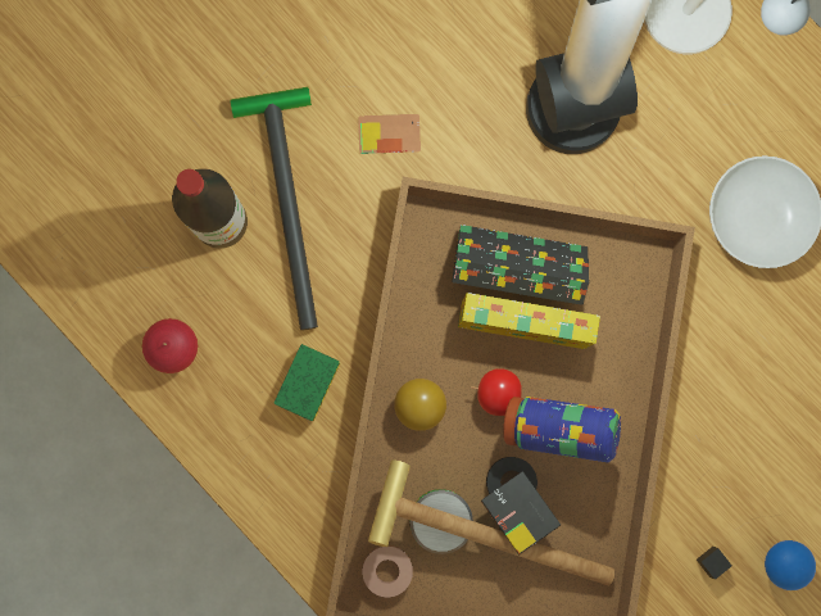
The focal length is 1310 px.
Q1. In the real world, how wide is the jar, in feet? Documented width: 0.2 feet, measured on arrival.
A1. 0.2 feet

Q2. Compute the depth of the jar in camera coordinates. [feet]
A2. 5 feet

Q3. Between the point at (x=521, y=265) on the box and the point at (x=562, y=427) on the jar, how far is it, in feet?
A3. 0.7 feet

